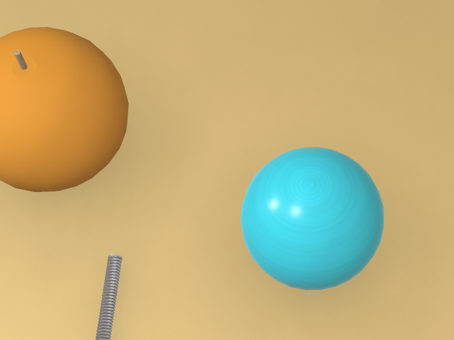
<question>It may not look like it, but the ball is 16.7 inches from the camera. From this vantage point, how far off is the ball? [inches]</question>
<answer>16.7 inches.</answer>
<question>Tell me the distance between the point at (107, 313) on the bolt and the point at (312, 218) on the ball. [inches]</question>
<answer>3.8 inches.</answer>
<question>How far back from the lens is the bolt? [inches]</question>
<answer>18 inches.</answer>
